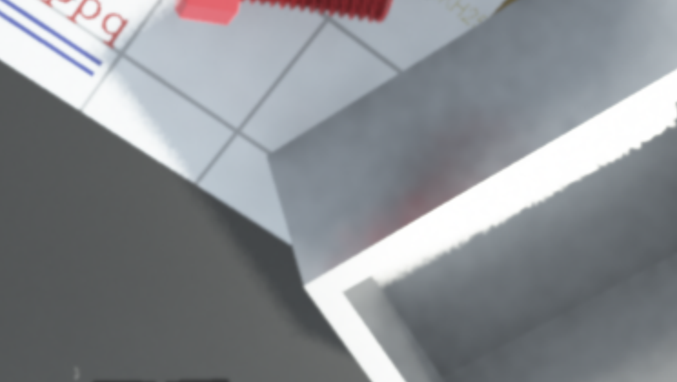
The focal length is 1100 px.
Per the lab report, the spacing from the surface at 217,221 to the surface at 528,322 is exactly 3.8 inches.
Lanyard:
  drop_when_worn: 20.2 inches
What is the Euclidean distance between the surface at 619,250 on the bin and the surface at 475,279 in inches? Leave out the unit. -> 1.6
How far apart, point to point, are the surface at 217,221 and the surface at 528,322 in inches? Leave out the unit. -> 3.8
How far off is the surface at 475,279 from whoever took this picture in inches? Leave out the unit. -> 12.5
